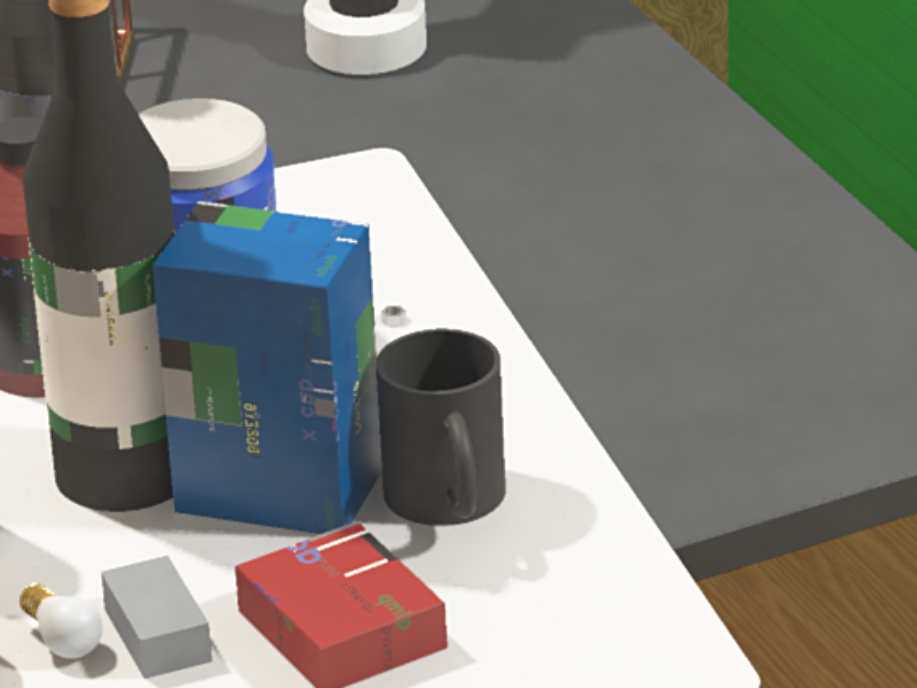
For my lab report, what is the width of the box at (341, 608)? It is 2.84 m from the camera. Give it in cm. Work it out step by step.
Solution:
Distance from the camera = 284.0 cm (as stated)
Edges: (265, 635), (417, 578)
Size in pixels = sqrt((417 - 265)**2 + (635 - 578)**2) = 162 px
Focal length ~ 4410 px
Physical size = distance from the camera * size in pixels / focal length = 284.0 * 162 / 4410 = 10.4 cm
